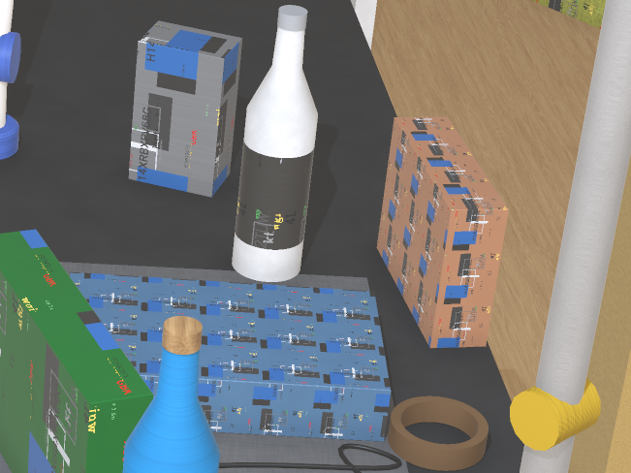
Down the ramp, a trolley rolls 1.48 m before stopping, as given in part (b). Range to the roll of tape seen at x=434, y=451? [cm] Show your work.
Real size ≈ 9.3 cm
Opposite edges: (390, 425), (485, 441)
Size in pixels = √((485 − 390)² + (441 − 425)²) = 96 px
Focal length ≈ 2160 px
Depth = focal length × real size / size in pixels = 2160 × 9.3 / 96 = 209.2 cm
